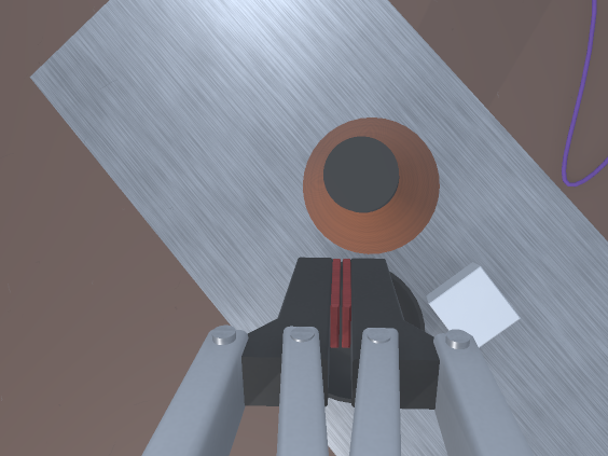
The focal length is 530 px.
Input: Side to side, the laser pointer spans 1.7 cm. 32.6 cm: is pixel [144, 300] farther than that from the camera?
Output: Yes.
